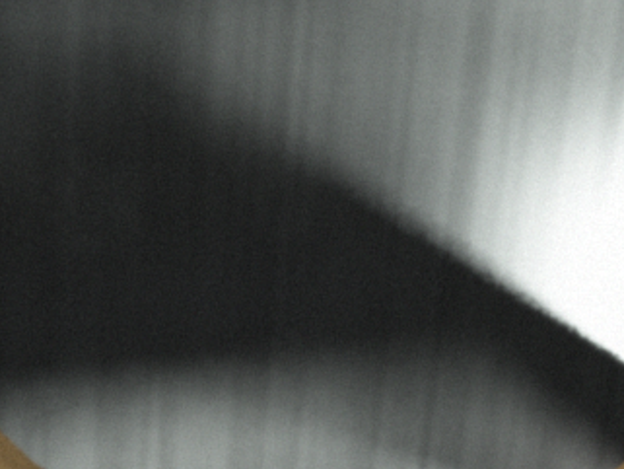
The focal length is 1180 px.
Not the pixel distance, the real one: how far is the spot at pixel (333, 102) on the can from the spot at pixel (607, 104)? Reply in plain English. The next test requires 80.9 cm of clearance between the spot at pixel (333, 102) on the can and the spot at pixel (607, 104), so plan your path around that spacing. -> It's about 2.2 cm.
